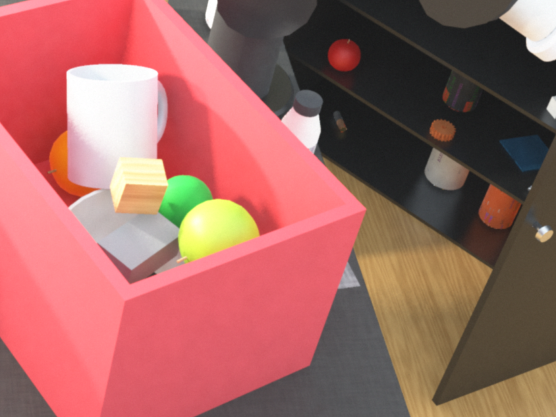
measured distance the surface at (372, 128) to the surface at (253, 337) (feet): 5
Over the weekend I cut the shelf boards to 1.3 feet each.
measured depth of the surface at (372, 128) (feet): 10
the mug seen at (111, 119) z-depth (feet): 4
